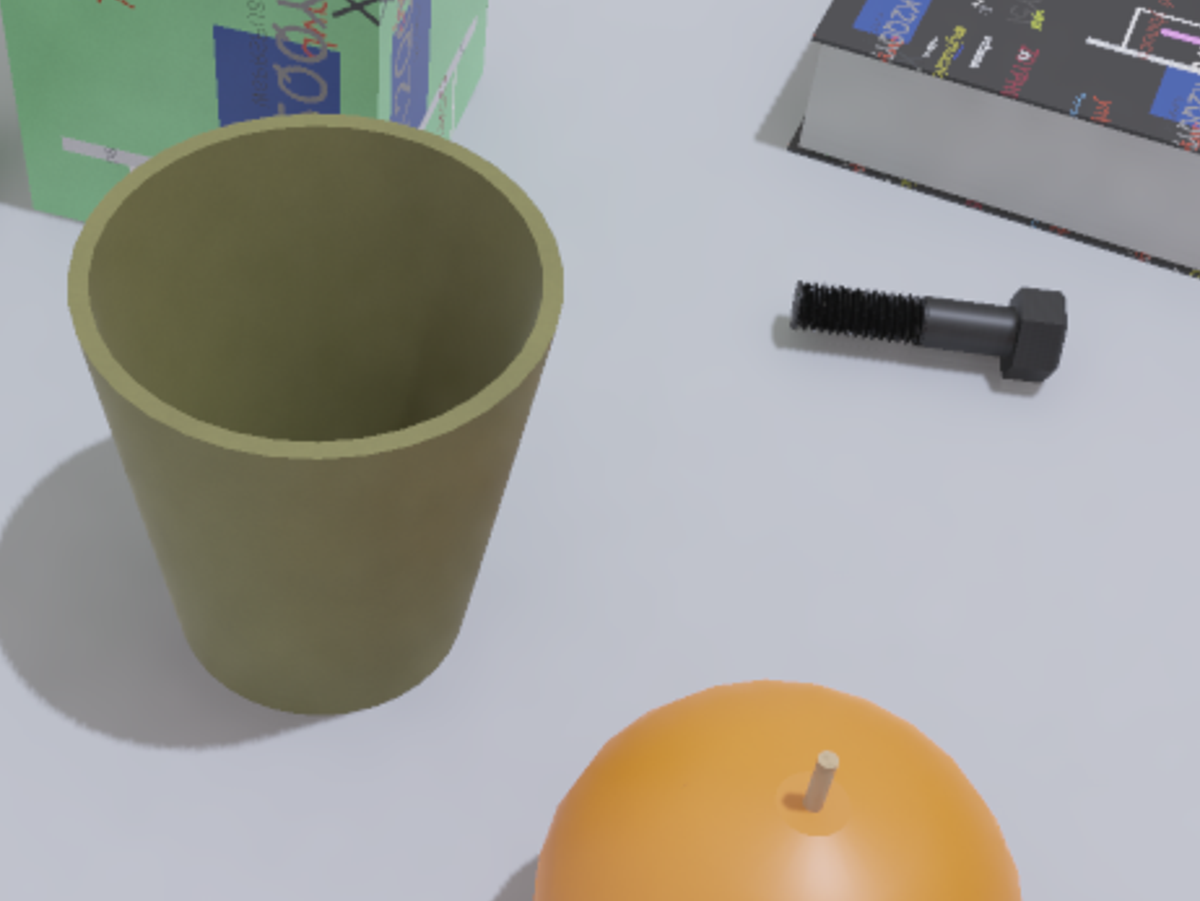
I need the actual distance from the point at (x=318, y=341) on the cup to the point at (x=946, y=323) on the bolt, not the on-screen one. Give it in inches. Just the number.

4.8

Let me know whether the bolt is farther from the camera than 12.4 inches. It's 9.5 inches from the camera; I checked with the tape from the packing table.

no

